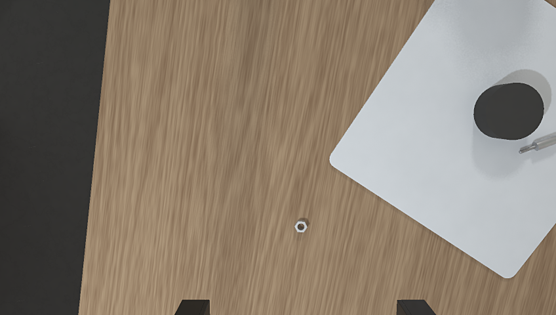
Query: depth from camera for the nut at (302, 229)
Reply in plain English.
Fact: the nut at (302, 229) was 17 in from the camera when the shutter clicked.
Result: Along the camera's viewing axis, the nut at (302, 229) is 17 in out.
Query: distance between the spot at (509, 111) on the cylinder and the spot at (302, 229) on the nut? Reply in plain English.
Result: From the spot at (509, 111) on the cylinder to the spot at (302, 229) on the nut it is 10 in.
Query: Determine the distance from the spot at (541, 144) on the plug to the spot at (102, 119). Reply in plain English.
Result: In the real scene, the spot at (541, 144) on the plug and the spot at (102, 119) are separated by 20 in, point to point.
